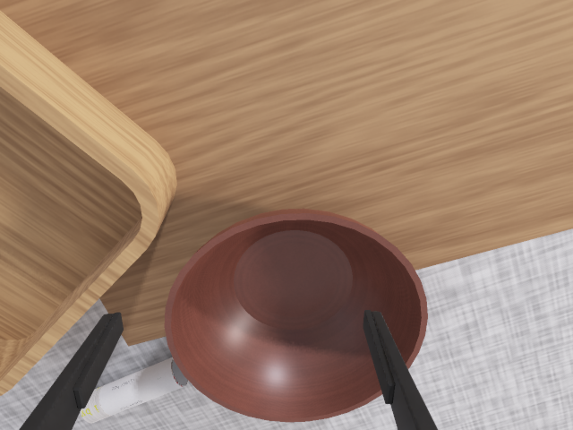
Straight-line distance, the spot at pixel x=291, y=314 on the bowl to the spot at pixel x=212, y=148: 10.4cm.
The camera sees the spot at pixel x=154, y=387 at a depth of 25.9cm.
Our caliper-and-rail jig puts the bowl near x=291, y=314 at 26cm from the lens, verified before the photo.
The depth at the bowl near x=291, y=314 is 26cm.
